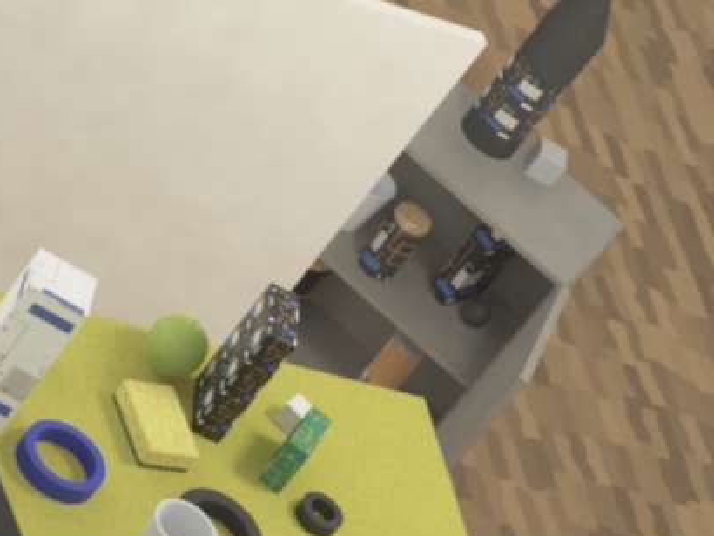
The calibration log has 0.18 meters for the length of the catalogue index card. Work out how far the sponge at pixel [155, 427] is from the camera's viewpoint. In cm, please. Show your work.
Real span ≈ 11.0 cm
Endpoints: (139, 382), (171, 470)
Span in pixels = √((171 - 139)² + (470 - 382)²) = 94 px
Focal length ≈ 3790 px
Distance from the camera = focal length · real span / span in pixels = 3790 · 11.0 / 94 = 443.5 cm
